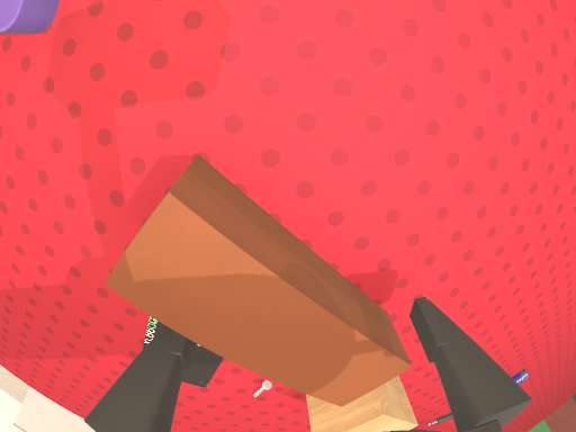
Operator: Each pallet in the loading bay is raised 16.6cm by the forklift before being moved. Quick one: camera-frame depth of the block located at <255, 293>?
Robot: About 9.7cm
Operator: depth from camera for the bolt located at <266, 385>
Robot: About 18.8cm
